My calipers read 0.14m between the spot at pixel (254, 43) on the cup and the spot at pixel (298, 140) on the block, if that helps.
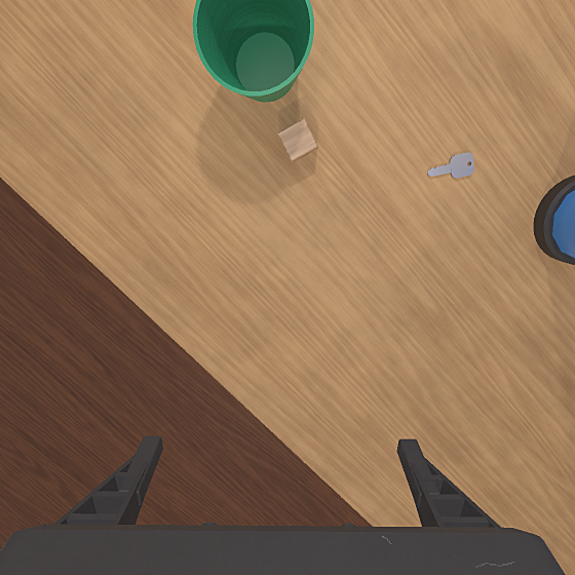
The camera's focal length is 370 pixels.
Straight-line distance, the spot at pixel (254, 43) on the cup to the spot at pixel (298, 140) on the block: 0.14m.
